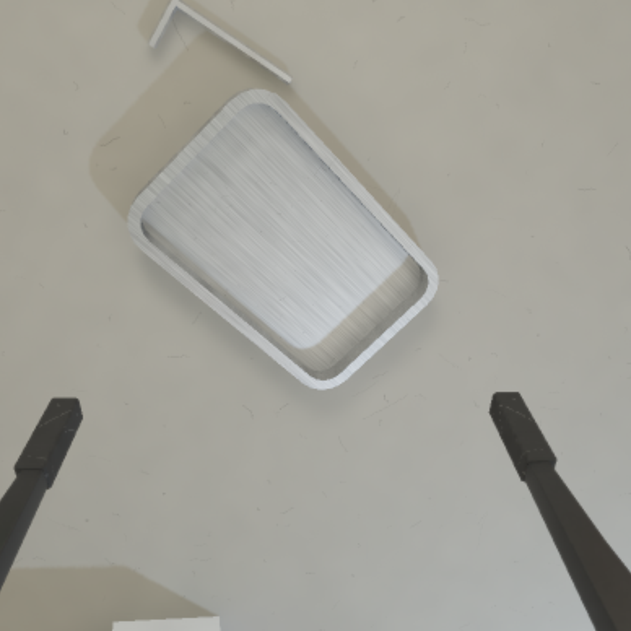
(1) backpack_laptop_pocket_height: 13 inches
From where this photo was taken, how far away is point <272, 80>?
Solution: That's 8 inches.
